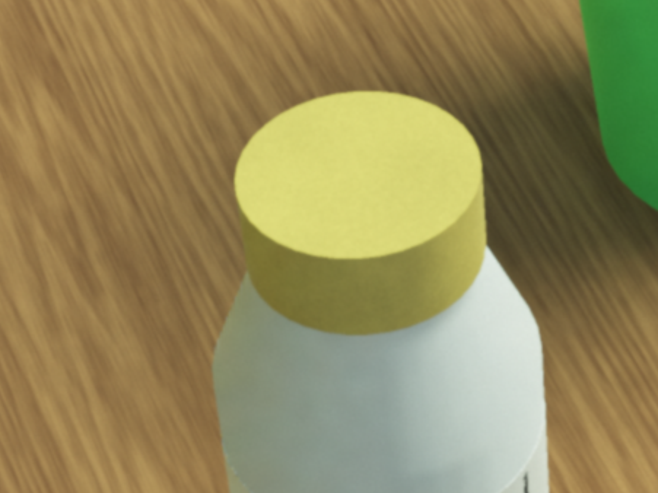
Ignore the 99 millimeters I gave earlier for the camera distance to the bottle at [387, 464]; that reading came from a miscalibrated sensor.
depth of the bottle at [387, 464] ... 363 millimeters
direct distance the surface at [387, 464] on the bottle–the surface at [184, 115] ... 176 millimeters
